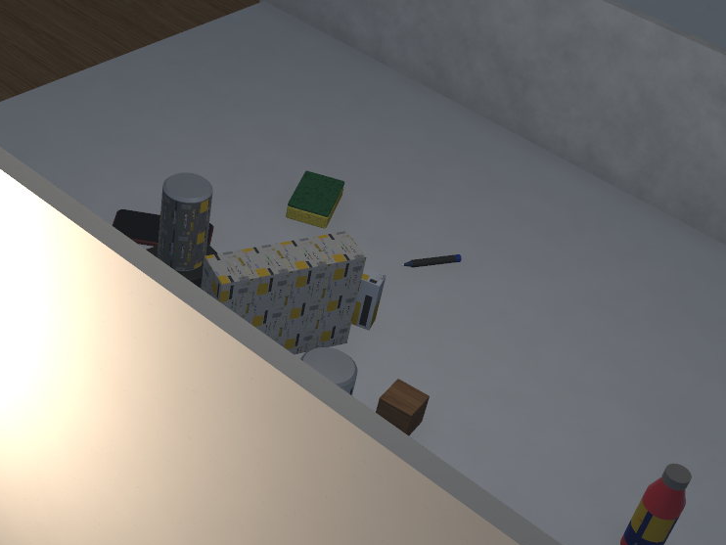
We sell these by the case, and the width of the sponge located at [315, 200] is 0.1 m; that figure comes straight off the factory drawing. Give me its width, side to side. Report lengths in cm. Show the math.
Real size = 10.0 cm (your figure)
Answer: 10.0 cm
